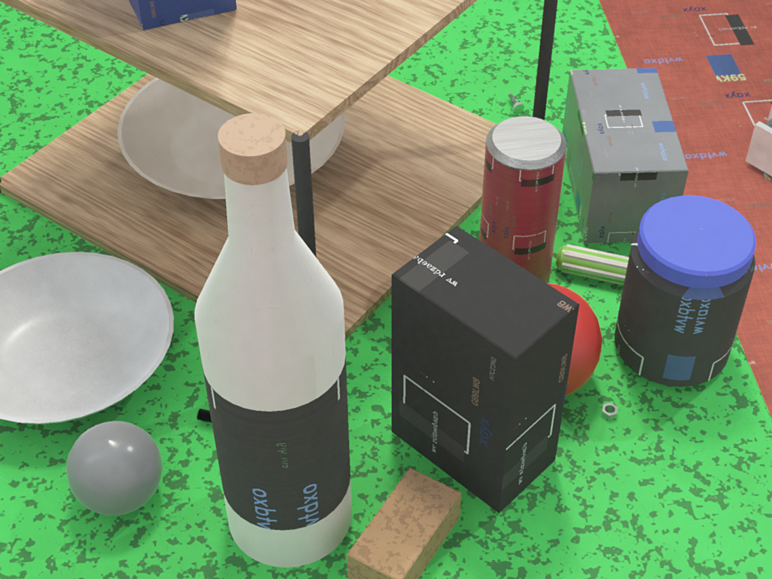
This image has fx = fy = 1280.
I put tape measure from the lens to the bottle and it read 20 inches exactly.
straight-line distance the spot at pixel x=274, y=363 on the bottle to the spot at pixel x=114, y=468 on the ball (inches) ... 5.6
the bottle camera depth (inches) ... 20
